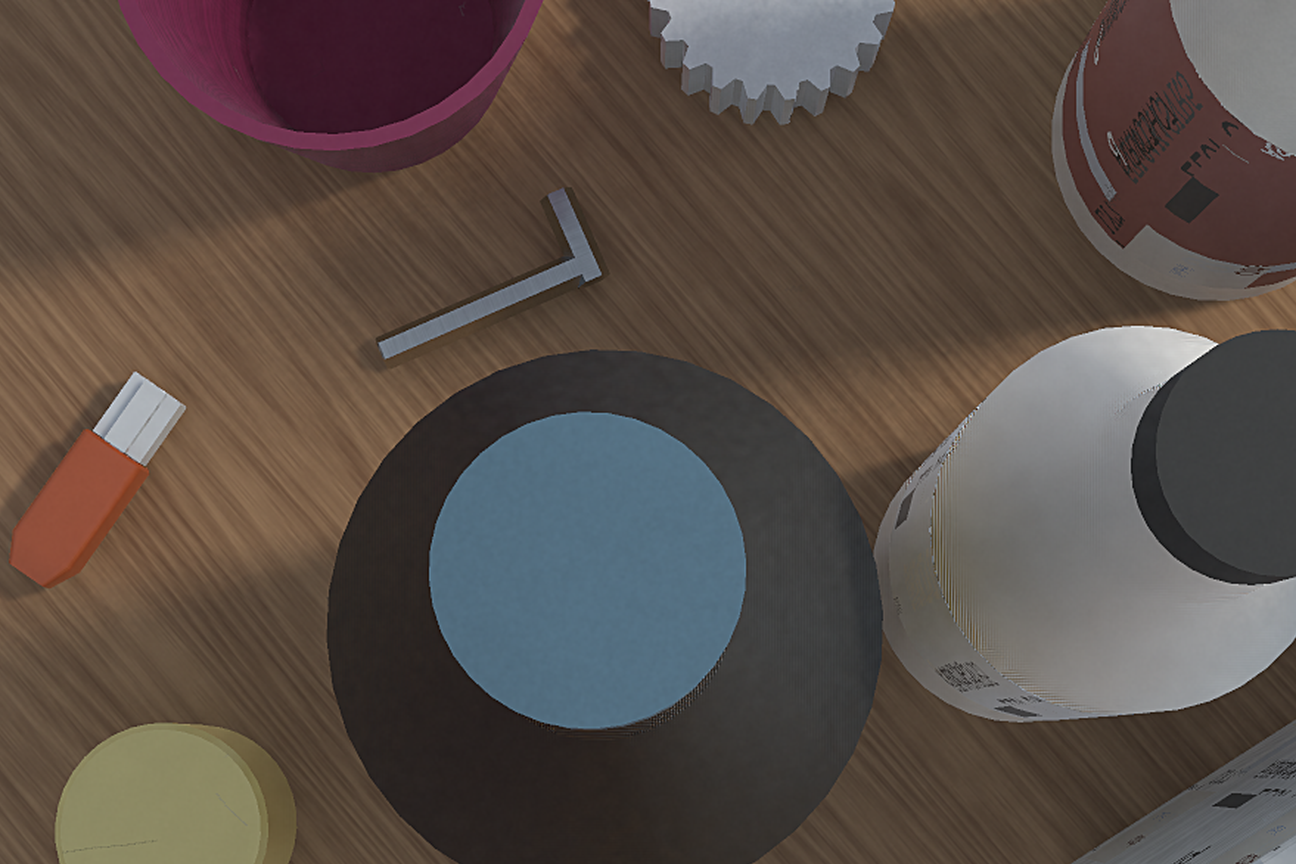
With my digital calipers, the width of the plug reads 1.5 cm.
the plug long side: 4.4 cm
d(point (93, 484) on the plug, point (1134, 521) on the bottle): 25.5 cm
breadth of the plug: 1.5 cm
